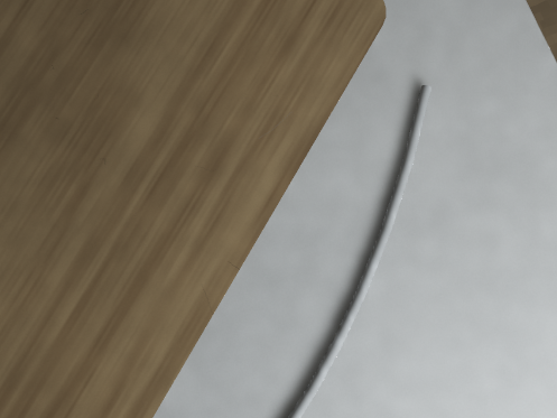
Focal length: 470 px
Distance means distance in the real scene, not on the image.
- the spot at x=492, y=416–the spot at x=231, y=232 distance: 0.185 m.
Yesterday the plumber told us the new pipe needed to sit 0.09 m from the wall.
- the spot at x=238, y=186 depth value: 0.282 m.
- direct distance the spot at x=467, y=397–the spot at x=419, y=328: 0.047 m.
